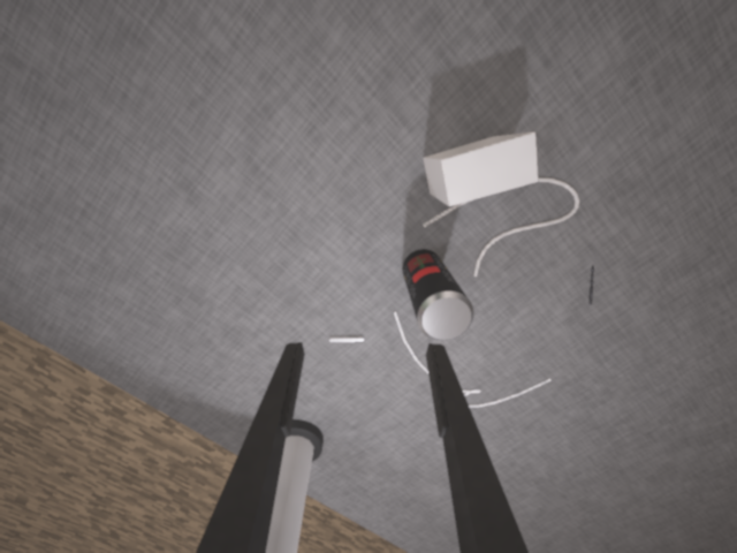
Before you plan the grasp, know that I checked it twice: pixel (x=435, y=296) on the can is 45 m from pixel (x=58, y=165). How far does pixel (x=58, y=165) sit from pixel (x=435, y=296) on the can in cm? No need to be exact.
That 45 m doesn't fit this picture. I'd estimate 45 centimetres.

